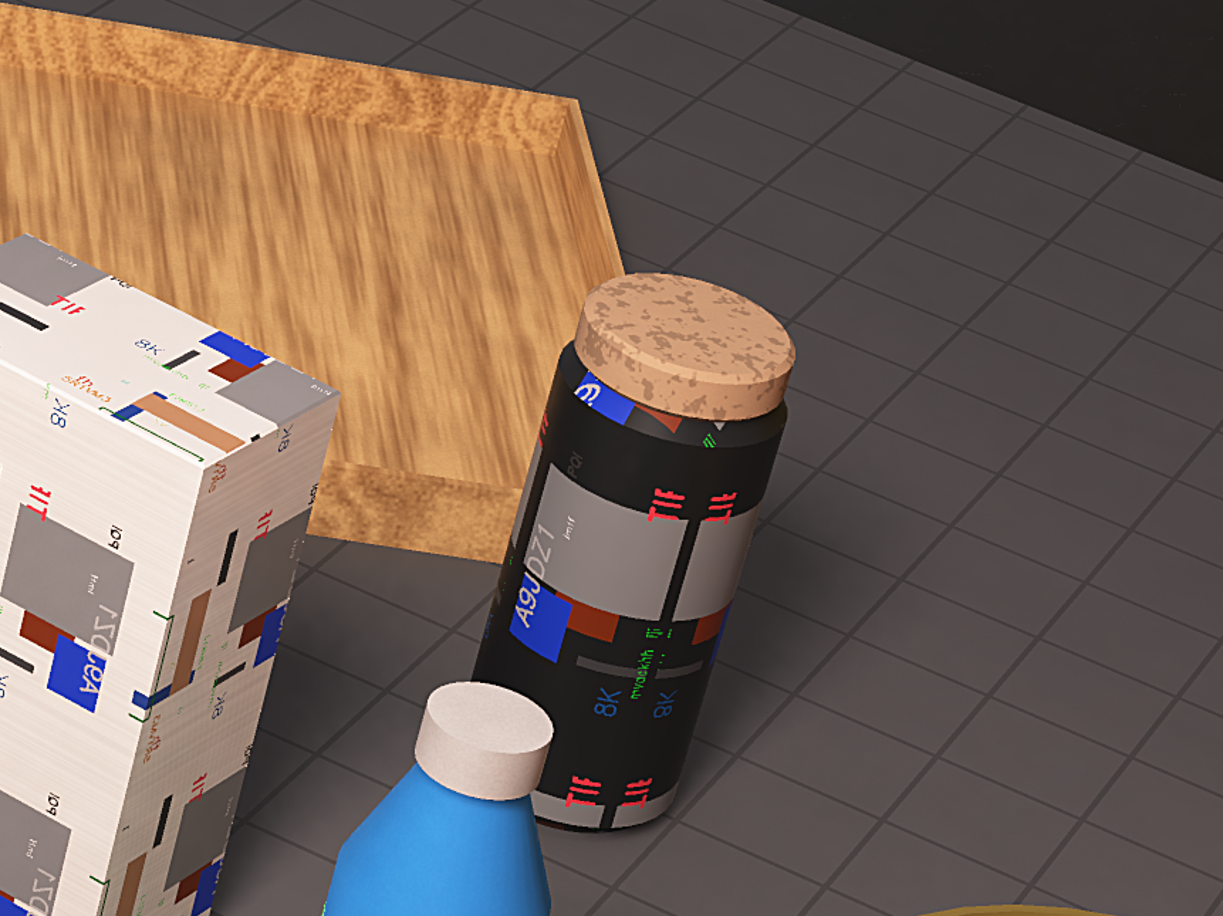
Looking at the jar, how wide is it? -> For the jar, the width is 0.06 meters.
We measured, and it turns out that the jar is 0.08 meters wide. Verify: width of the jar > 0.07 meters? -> yep
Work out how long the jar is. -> The span of the jar along its longest direction is 0.2 meters.
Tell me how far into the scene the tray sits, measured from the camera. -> The camera sees the tray at a depth of 2.32 meters.
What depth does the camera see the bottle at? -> The depth of the bottle is 1.63 meters.
